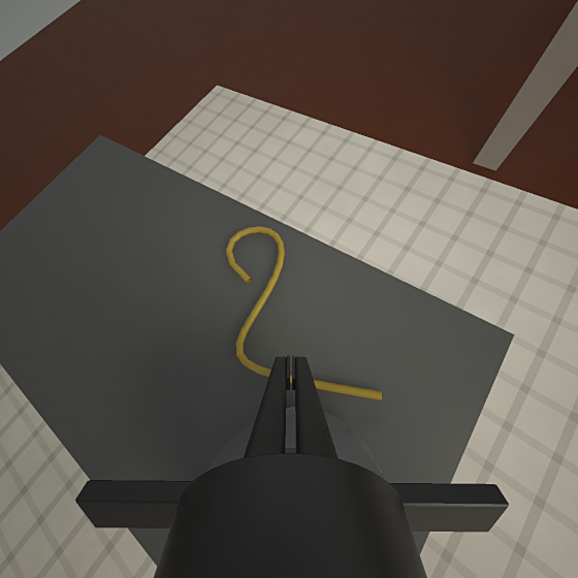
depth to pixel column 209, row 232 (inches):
10
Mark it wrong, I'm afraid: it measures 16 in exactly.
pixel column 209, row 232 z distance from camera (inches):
16
